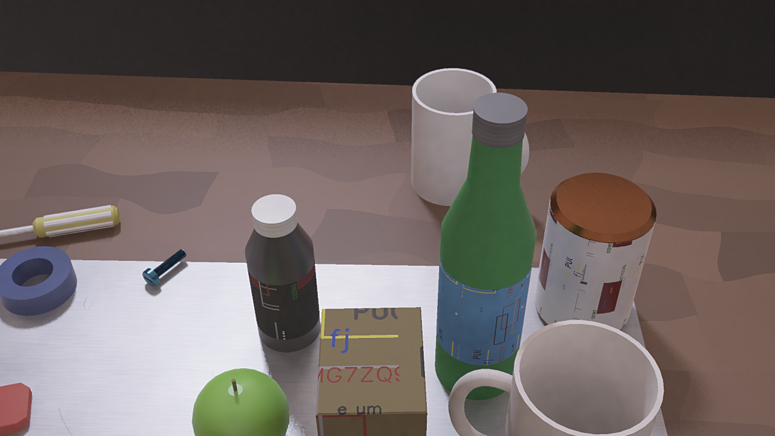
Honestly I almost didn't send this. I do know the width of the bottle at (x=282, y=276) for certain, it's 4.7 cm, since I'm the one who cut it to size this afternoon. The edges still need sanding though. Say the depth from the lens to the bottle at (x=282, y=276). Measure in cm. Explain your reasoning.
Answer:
Real span ≈ 4.7 cm (from the question)
Edge pixels: (248, 278), (315, 268)
Apparent span = sqrt((315 - 248)^2 + (278 - 268)^2) = 68 px
Focal length ≈ 840 px
Depth = focal length * real span / apparent span = 840 * 4.7 / 68 = 58.1 cm
